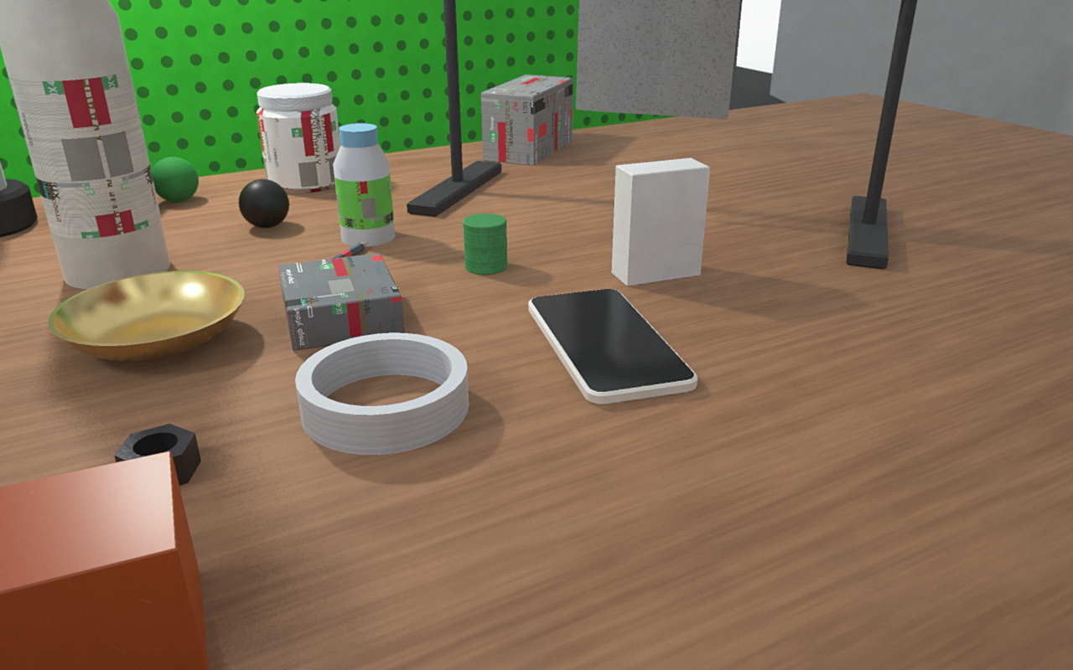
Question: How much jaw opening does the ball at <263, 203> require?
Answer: Roughly 42 millimetres

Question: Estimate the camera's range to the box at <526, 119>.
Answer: Roughly 911 millimetres

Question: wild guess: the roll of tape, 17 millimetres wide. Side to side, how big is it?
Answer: Roughly 87 millimetres

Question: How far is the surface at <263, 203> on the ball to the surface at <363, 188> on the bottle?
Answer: Roughly 101 millimetres

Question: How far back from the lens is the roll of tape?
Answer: Roughly 421 millimetres

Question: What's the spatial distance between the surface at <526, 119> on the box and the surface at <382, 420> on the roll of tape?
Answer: Roughly 568 millimetres

